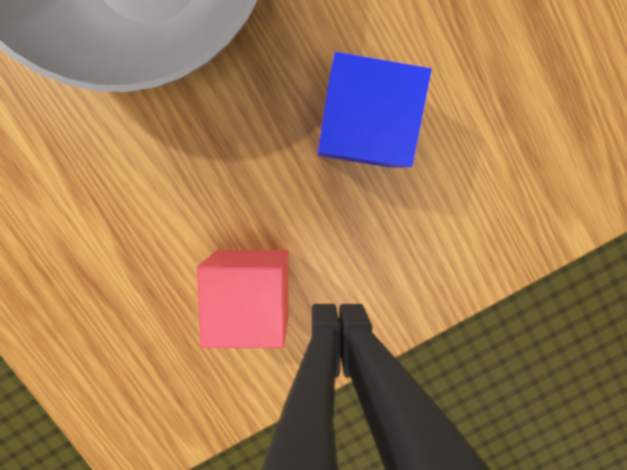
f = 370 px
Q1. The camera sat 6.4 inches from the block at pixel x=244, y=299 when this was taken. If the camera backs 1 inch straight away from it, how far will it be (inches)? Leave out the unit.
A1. 7.4

